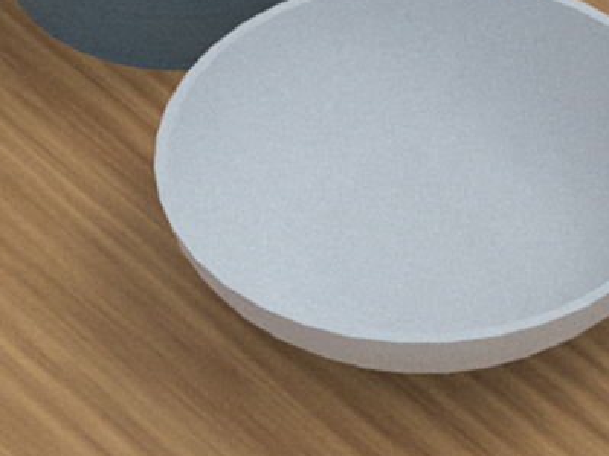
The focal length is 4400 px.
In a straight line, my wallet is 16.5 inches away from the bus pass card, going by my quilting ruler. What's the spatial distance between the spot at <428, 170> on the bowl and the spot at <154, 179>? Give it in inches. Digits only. 2.8
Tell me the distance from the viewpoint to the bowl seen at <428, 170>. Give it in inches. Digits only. 44.2
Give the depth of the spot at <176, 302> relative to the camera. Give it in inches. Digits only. 43.2
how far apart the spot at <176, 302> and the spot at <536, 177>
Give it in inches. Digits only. 3.9
